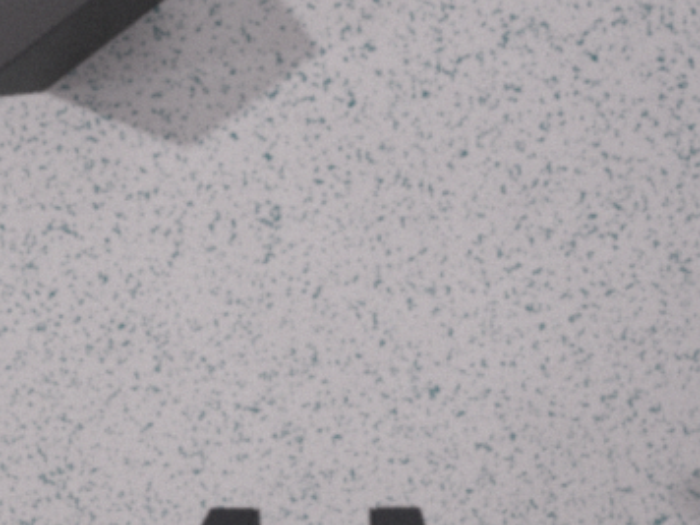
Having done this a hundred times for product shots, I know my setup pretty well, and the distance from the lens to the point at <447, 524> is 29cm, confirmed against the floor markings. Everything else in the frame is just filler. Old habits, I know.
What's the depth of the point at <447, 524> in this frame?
You said it's 29cm.
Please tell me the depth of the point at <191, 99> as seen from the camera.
25cm from the camera.
